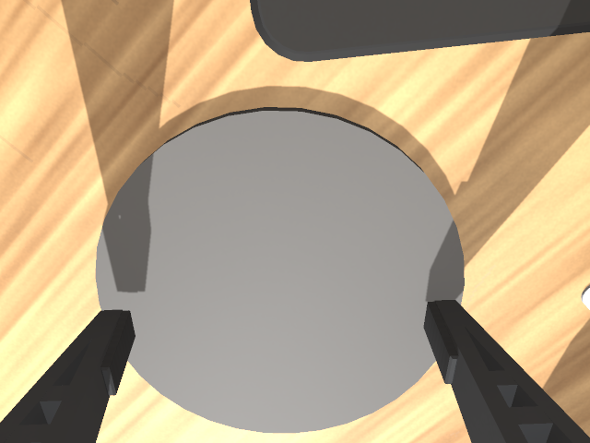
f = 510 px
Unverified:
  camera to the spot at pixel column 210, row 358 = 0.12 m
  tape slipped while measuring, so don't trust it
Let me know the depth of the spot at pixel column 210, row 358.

Depth: 0.129 m.

